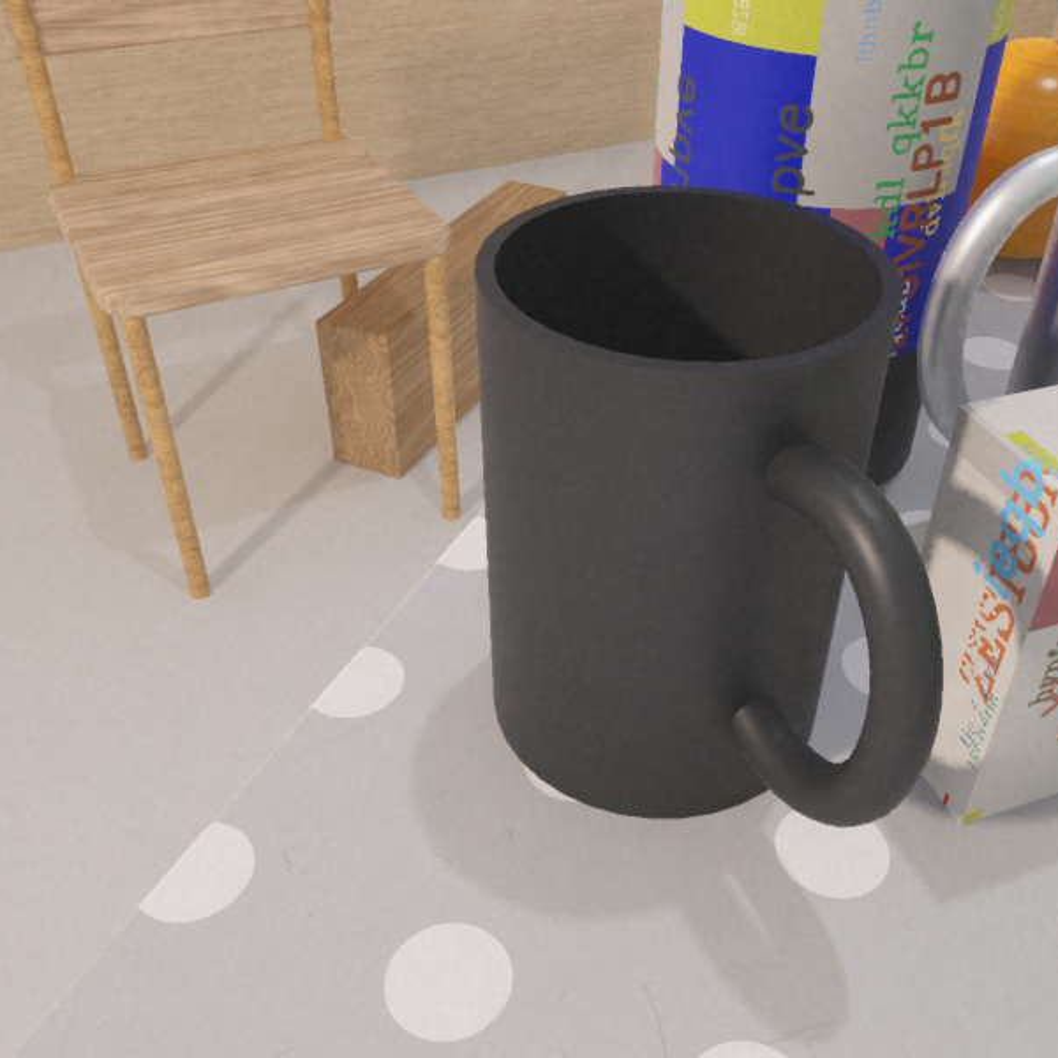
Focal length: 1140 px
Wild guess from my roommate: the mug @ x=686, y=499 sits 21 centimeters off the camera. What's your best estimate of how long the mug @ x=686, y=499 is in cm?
approximately 11.4 cm

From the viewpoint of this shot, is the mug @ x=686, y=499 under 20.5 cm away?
yes

